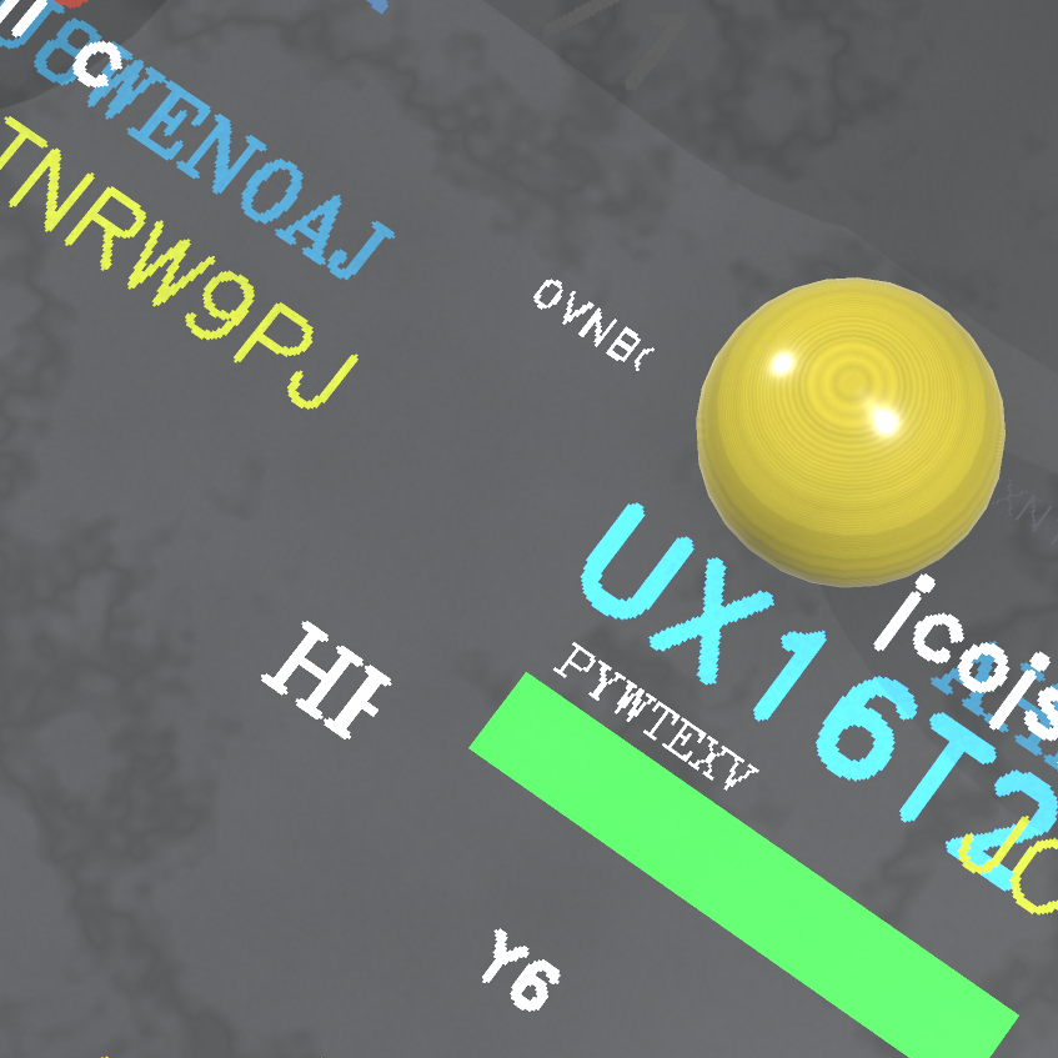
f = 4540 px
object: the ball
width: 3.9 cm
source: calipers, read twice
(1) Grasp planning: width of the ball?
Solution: 3.9 cm.
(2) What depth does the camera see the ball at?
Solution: Roughly 56.4 cm.
